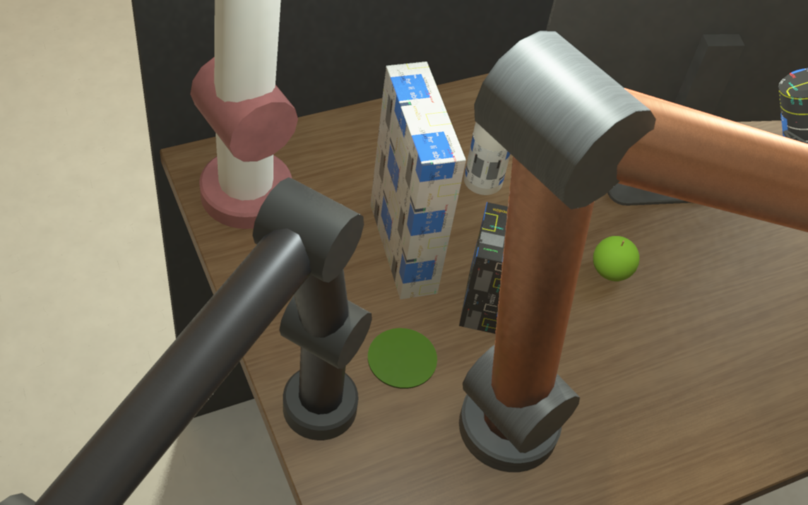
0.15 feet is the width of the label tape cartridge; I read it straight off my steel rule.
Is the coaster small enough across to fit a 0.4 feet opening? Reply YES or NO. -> YES.
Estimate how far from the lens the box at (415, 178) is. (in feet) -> Around 4.3 feet.
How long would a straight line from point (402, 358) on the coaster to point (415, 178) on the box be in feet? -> Around 0.9 feet.
